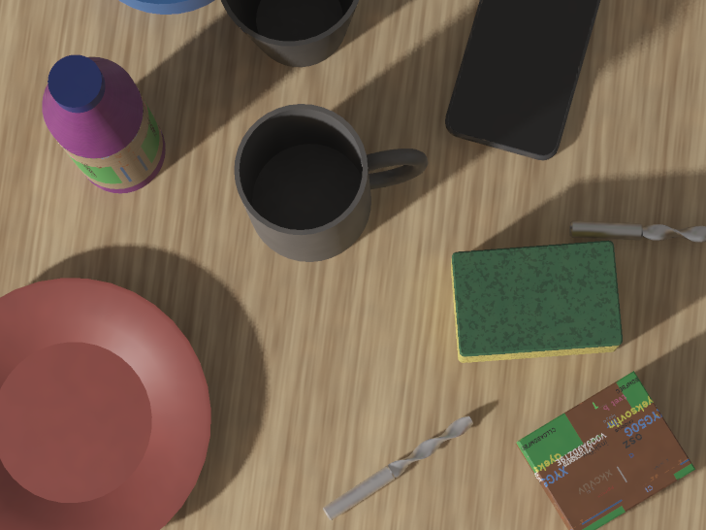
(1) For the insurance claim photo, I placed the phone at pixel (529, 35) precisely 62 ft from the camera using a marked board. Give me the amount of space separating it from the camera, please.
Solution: It looks closer to 4.2 ft, so I'd double-check that 62 ft.
